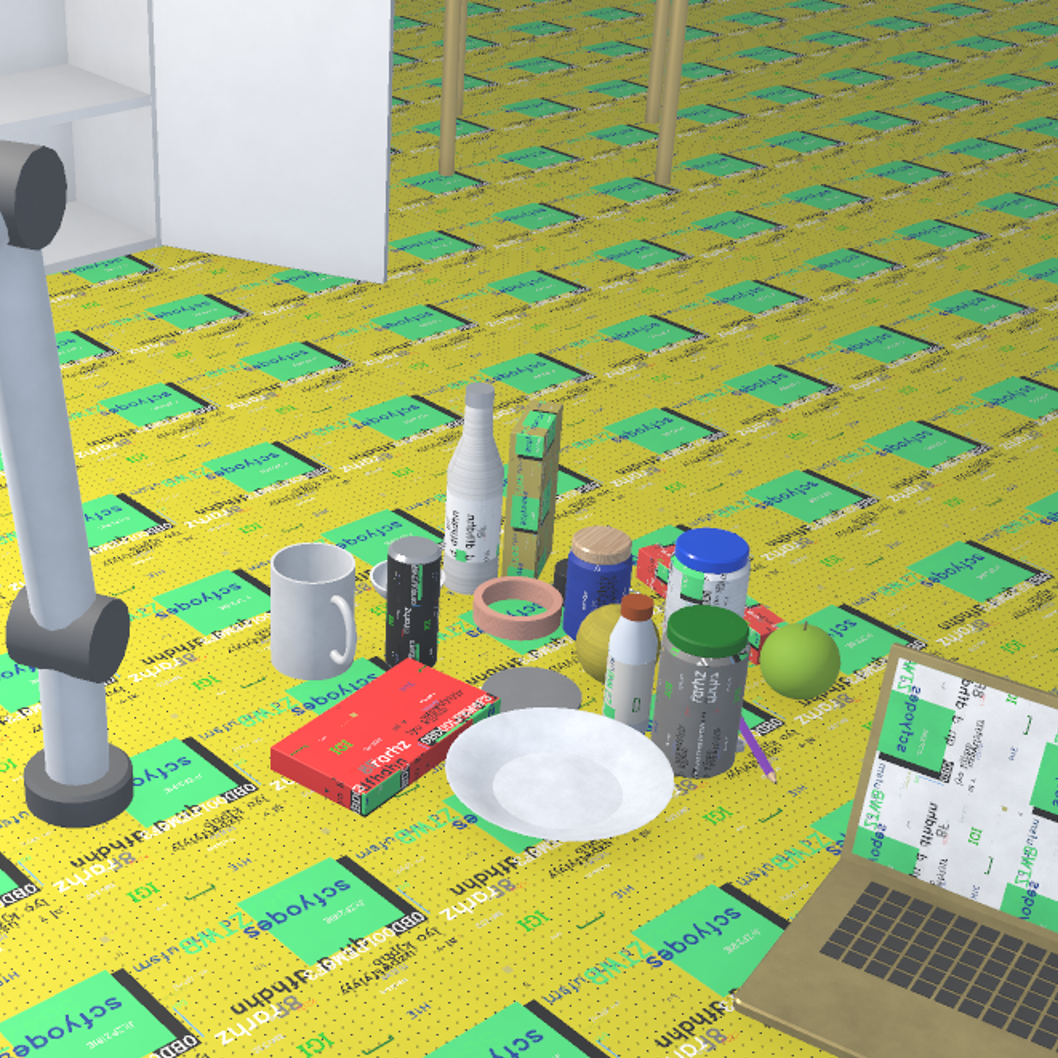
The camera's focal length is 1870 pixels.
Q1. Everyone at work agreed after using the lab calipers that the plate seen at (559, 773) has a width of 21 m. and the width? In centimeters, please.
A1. Roughly 21cm. The 21 m figure must have the wrong number or unit.

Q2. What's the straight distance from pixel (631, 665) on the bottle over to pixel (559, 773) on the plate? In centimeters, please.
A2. 12cm.

